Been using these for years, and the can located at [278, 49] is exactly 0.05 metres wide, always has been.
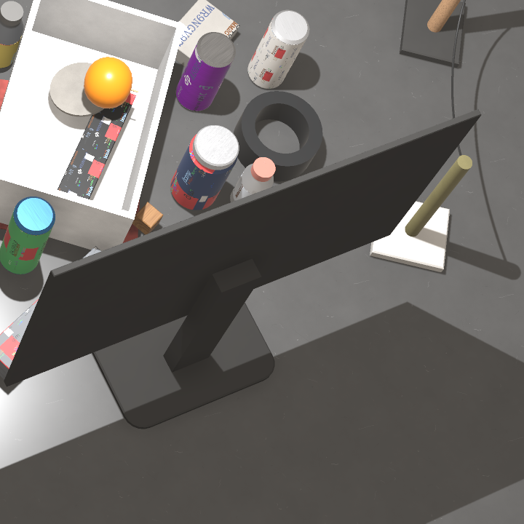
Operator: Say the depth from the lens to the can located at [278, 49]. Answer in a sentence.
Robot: The can located at [278, 49] sits 2.79 metres from the camera.
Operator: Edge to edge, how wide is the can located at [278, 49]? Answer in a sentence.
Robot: The width of the can located at [278, 49] is 0.05 metres.
